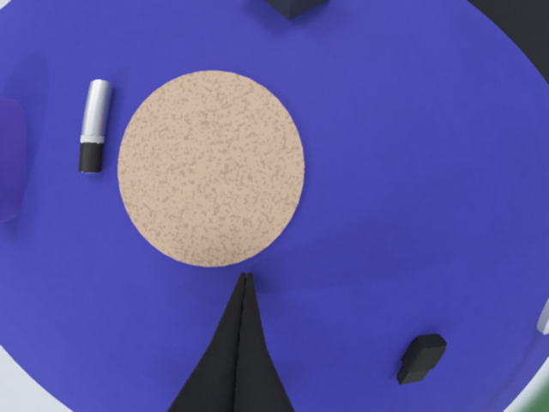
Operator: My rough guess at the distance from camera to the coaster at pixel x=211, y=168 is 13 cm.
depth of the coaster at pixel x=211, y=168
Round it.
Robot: approximately 10 cm
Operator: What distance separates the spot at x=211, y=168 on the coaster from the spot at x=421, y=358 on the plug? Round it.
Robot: approximately 17 cm
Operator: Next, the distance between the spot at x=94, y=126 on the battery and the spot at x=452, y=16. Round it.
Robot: approximately 23 cm
